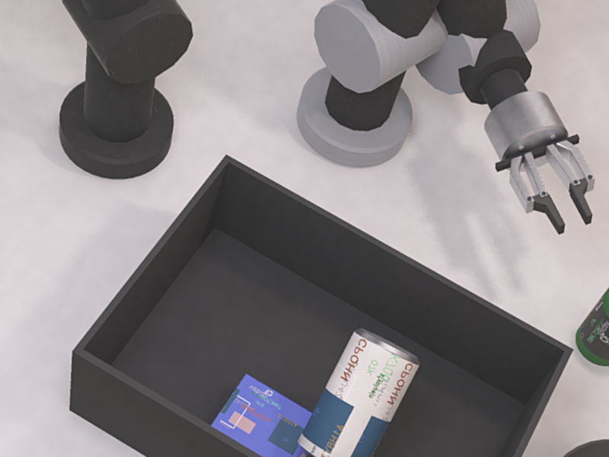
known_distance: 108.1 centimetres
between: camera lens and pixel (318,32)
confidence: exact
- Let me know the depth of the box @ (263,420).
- In camera coordinates, the box @ (263,420) has a depth of 98.1 centimetres.
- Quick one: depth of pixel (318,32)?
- The camera is separated from pixel (318,32) by 108.1 centimetres.
